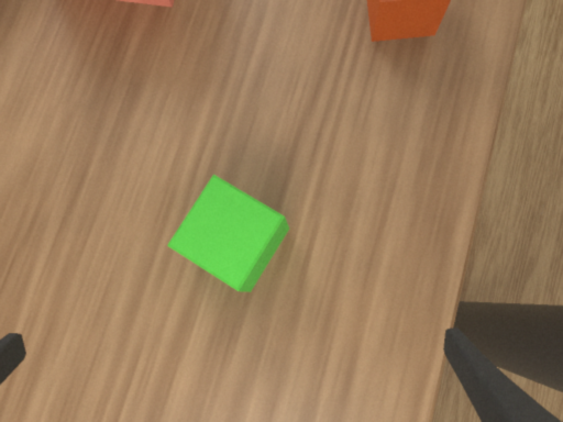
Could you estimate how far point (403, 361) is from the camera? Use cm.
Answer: 20 cm
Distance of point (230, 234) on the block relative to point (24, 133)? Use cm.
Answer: 14.1 cm
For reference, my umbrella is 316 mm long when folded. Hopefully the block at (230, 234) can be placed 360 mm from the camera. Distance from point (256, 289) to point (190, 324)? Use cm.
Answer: 3.6 cm
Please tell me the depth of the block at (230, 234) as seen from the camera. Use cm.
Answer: 18.1 cm
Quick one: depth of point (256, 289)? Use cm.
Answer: 21.2 cm
